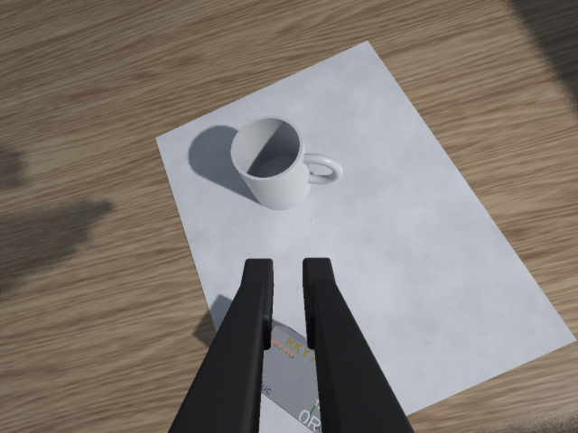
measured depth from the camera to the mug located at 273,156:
40.1 cm
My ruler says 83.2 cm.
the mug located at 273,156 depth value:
83.2 cm
